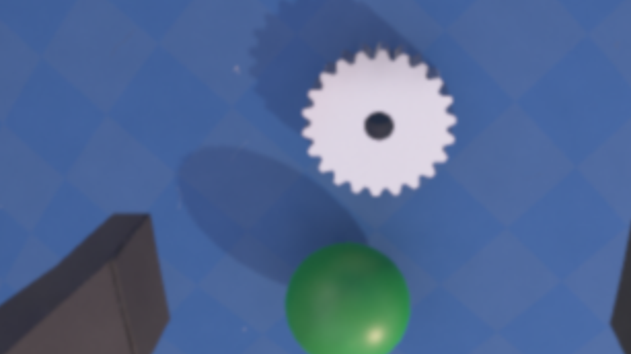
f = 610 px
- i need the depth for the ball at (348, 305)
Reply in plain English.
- Roughly 183 millimeters.
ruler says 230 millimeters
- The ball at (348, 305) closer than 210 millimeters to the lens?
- nope
